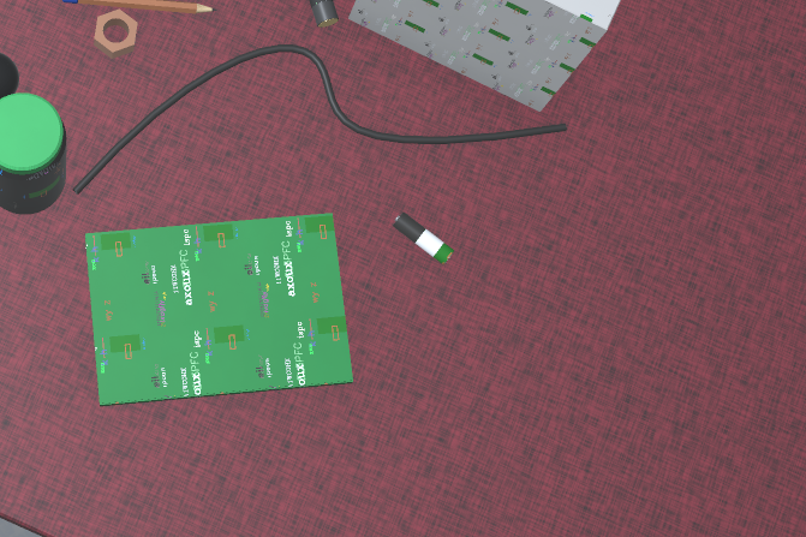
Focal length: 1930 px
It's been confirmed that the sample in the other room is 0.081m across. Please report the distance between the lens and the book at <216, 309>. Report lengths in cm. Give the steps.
Physical size: about 13.3 cm
Endpoints: (210, 223), (226, 394)
Size in pixels = sqrt((226 - 210)^2 + (394 - 223)^2) = 172 px
Depth = focal length * physical size / size in pixels = 1930 * 13.3 / 172 = 149.2 cm
